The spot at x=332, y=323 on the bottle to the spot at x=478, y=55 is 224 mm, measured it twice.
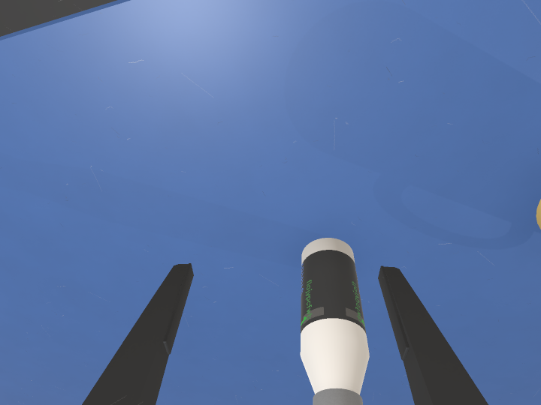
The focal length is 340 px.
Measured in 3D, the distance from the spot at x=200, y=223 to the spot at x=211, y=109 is 126 mm.
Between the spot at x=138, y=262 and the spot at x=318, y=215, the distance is 221 mm.
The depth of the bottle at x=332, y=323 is 266 mm.
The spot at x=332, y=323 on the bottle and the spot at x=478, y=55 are 224 mm apart.
